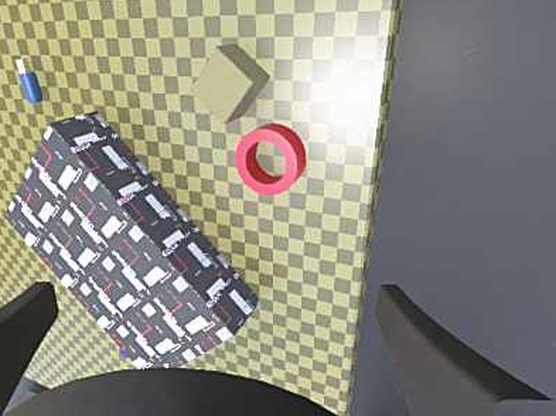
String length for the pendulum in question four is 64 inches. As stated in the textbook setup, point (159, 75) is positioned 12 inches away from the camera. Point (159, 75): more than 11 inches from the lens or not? yes
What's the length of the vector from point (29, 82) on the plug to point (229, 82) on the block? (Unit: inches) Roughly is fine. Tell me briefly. Straight line: 8 inches.
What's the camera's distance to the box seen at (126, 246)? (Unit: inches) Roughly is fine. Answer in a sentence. The camera is 12 inches from the box seen at (126, 246).
